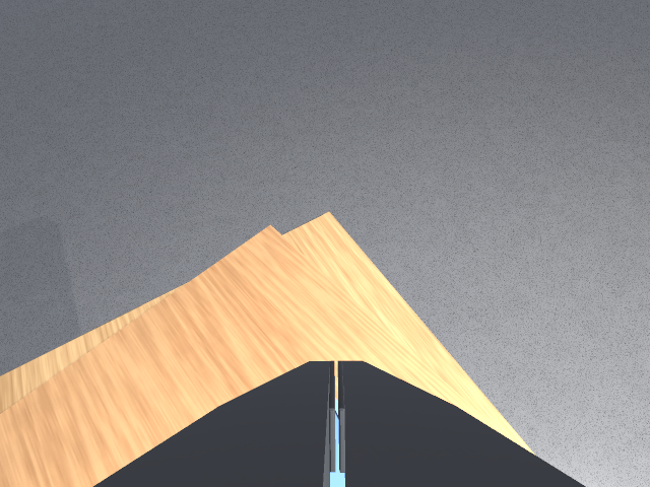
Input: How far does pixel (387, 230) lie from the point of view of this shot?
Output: Maybe 1266mm.
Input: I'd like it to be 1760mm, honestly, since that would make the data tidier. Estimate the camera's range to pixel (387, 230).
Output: It's about 1266mm away.
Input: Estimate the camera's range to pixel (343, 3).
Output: Estimated at 2436mm.
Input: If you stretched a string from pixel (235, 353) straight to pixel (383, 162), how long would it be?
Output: 1229mm
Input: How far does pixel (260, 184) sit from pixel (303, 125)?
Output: Looks like 410mm.
